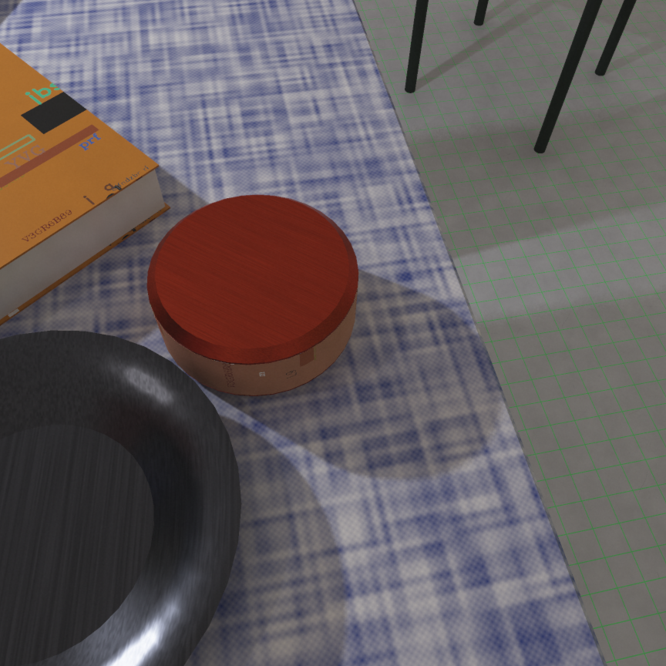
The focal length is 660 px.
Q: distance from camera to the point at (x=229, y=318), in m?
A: 0.249 metres
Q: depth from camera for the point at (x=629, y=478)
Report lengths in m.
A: 1.177 metres
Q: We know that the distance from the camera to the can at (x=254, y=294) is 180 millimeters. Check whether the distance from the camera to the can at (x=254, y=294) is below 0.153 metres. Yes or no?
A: No
